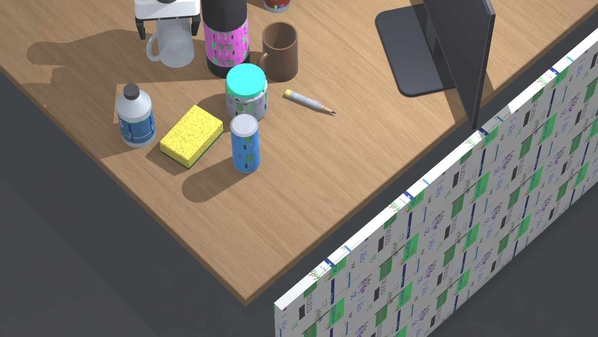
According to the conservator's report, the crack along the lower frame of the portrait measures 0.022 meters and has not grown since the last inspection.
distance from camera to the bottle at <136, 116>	2.79 meters
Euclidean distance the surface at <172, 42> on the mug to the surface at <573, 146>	0.97 meters
